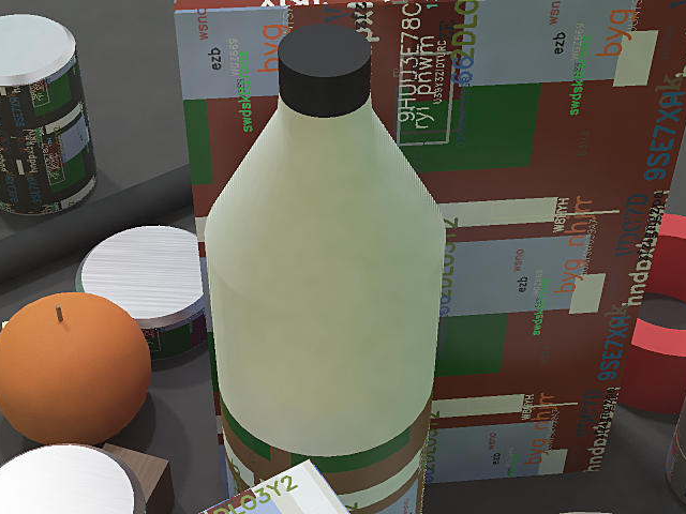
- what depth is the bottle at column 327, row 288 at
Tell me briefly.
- I'd say 415 mm.
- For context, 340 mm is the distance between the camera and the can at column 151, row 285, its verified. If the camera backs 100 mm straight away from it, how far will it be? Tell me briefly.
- That would be 440 mm.
